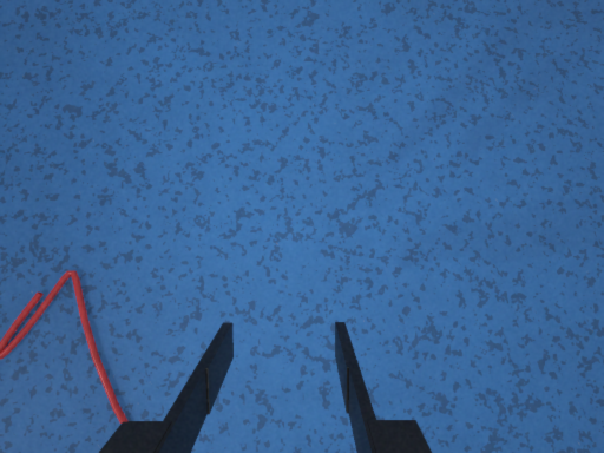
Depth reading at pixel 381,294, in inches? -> about 10.5 in
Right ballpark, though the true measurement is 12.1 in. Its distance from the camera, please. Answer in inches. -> 12.1 in
